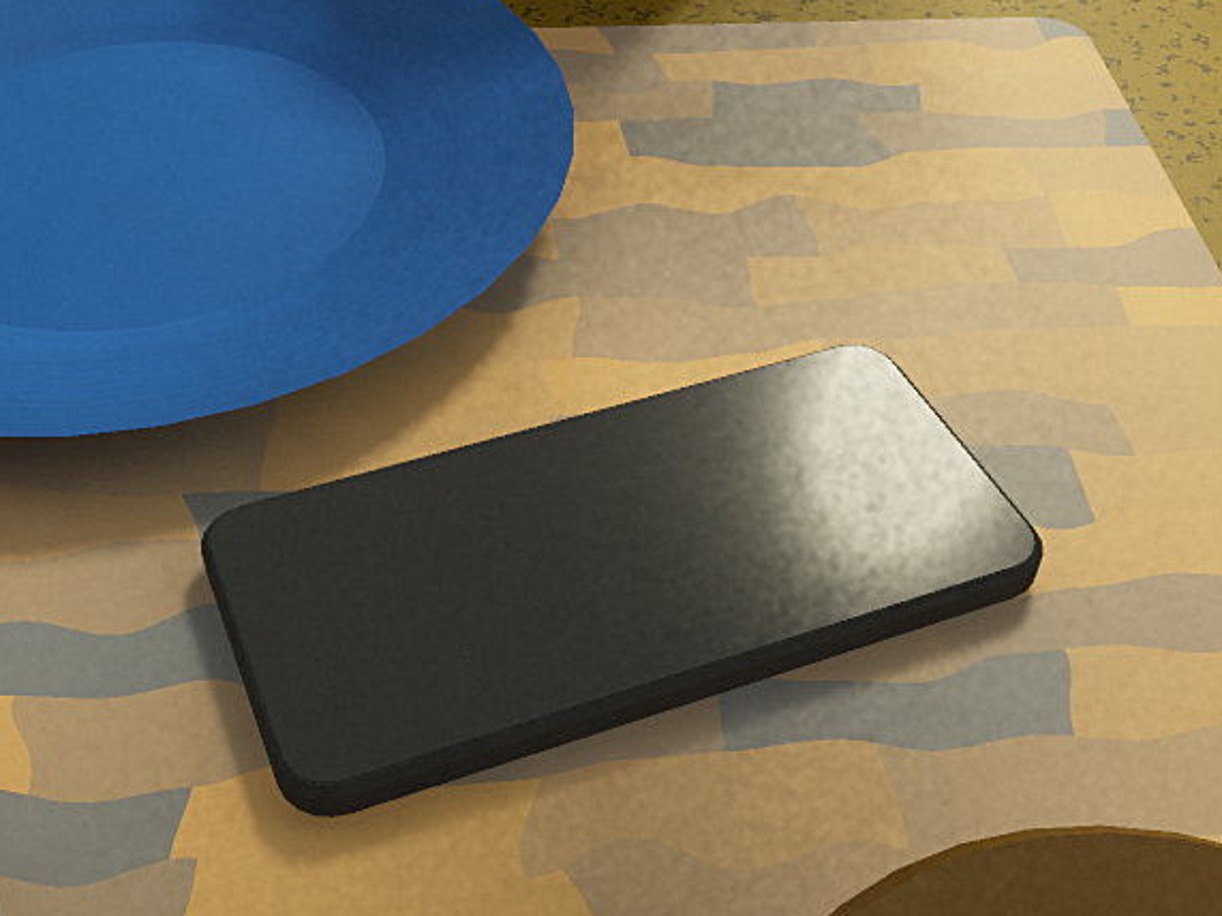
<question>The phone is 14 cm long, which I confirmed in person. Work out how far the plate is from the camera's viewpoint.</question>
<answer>33.8 cm</answer>
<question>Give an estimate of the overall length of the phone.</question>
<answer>14 cm</answer>
